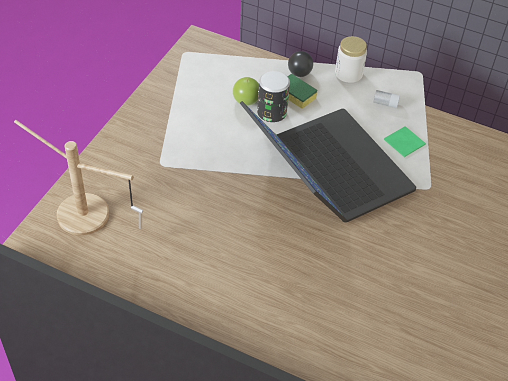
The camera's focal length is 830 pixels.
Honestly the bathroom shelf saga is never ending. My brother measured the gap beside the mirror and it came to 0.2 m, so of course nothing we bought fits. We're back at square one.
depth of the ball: 2.12 m.
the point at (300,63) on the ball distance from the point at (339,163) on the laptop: 0.32 m.
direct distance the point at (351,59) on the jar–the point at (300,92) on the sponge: 0.15 m.
